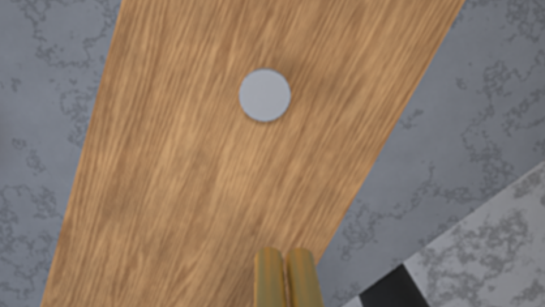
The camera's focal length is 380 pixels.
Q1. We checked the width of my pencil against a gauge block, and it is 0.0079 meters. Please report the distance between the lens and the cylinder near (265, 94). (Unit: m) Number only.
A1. 0.368

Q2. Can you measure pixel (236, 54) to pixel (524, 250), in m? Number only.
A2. 1.551

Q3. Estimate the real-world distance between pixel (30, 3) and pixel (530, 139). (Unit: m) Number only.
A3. 0.517

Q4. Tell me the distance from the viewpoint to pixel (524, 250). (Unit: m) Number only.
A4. 1.473

